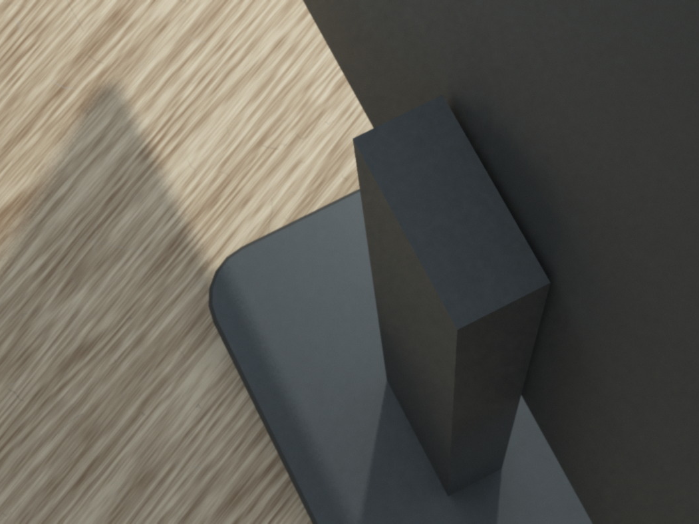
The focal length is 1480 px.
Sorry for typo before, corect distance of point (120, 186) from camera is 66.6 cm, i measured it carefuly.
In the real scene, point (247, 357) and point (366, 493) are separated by 7.7 cm, point to point.
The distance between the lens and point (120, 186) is 66.6 cm.
